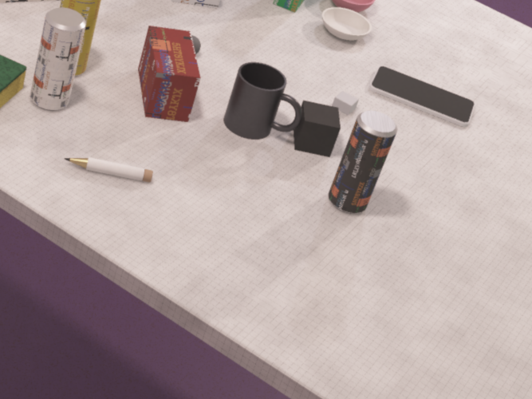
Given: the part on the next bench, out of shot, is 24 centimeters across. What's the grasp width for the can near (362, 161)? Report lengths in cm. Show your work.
Depth ~ 157.7 cm
Edges: (343, 154), (381, 170)
Span in the image = sqrt((381 - 343)**2 + (170 - 154)**2) = 41 px
Focal length ~ 1240 px
Physical span = depth * span in the image / focal length = 157.7 * 41 / 1240 = 5.2 cm
